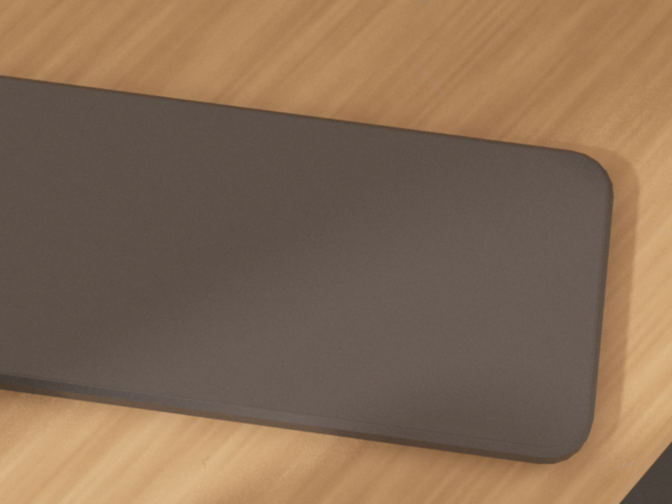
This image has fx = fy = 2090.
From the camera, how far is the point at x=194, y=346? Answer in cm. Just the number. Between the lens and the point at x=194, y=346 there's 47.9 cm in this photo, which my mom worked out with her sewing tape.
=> 47.9
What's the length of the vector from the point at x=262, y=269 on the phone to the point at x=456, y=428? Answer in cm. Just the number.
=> 5.9
